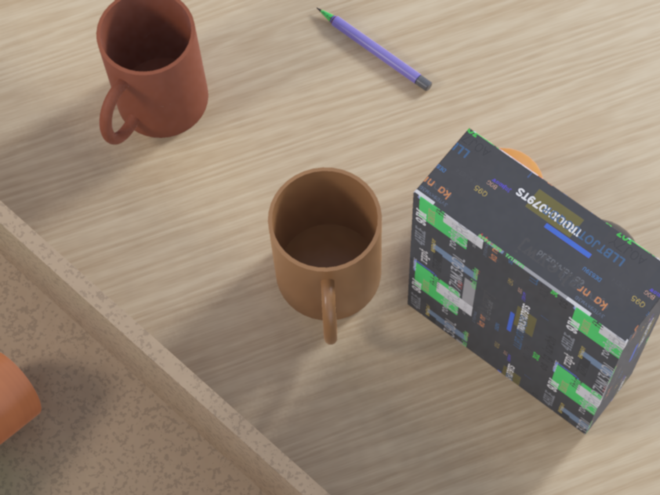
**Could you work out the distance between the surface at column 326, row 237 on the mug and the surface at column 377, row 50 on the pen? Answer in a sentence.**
Going straight from the surface at column 326, row 237 on the mug to the surface at column 377, row 50 on the pen covers 0.172 meters.

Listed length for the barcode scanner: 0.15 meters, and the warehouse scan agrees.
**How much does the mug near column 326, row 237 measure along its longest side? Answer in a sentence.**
The true length of the mug near column 326, row 237, not its pixel size, is 0.129 meters.

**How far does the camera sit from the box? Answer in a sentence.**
The z-distance from the camera to the box is 1.021 meters.

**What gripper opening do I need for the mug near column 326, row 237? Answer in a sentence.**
The width of the mug near column 326, row 237 is 0.081 meters.

